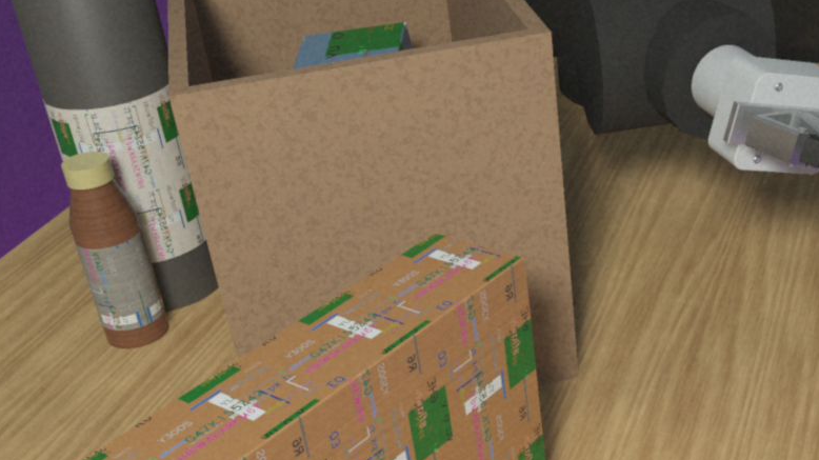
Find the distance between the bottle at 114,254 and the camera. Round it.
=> 0.83 meters
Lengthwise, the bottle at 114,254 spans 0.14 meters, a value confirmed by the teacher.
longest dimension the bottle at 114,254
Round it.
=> 0.14 meters
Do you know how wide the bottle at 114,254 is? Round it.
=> 0.04 meters
